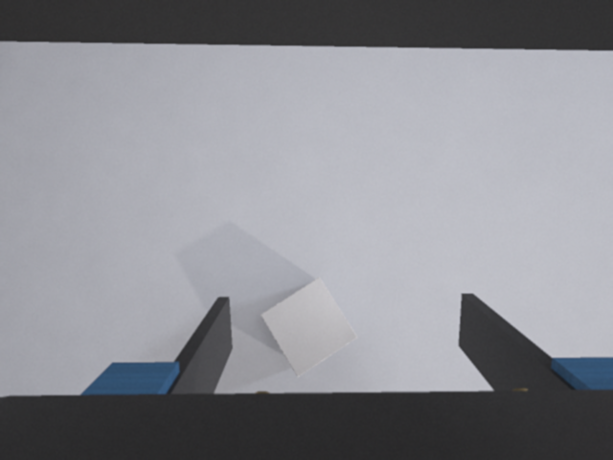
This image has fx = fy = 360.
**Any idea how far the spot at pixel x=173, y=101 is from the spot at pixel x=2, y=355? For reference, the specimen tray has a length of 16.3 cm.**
22.6 cm

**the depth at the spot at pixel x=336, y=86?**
29.5 cm

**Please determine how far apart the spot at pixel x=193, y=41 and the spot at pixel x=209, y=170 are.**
113.6 cm

